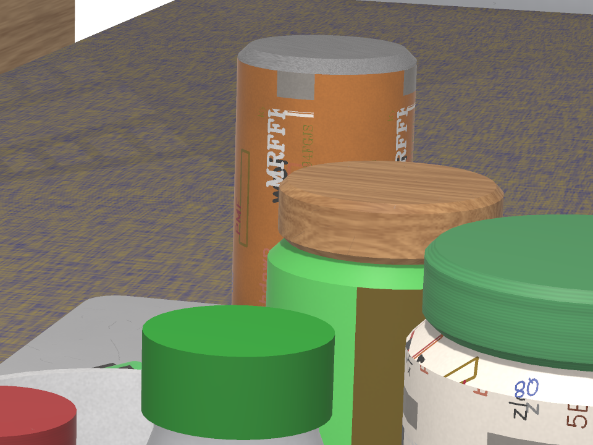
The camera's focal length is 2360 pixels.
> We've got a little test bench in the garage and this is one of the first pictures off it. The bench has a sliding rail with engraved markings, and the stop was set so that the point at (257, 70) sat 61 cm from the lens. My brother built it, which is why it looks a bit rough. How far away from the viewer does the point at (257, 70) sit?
61 cm
